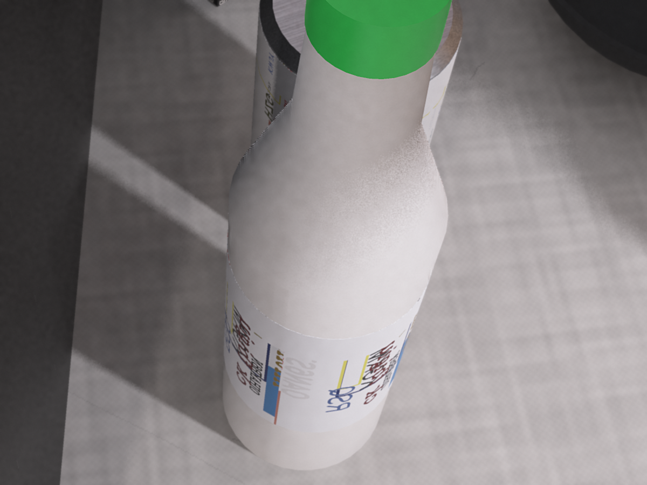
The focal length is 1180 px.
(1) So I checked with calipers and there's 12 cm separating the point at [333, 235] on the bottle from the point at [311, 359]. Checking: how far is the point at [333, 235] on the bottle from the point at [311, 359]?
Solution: 12 cm
